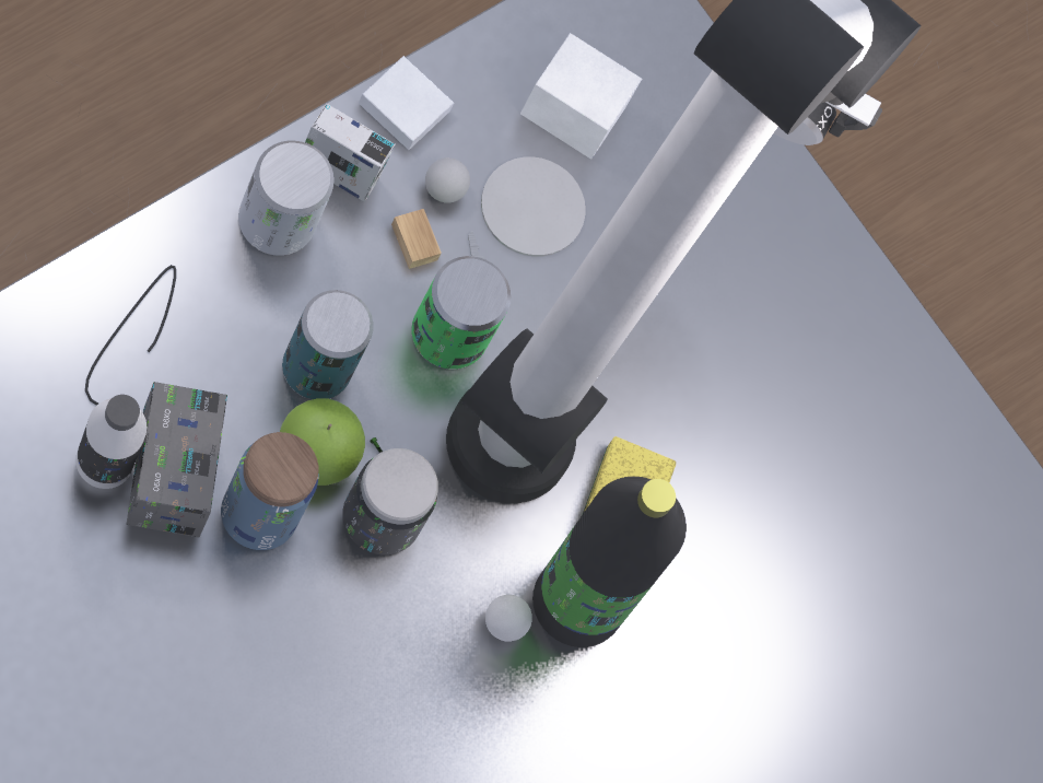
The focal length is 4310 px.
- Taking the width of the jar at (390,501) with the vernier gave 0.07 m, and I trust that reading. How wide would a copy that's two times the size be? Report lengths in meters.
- It works out to 0.14 m.
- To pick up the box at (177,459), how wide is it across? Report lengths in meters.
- 0.07 m
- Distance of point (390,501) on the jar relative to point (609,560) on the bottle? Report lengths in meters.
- It comes to 0.22 m.
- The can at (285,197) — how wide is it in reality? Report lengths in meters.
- 0.07 m
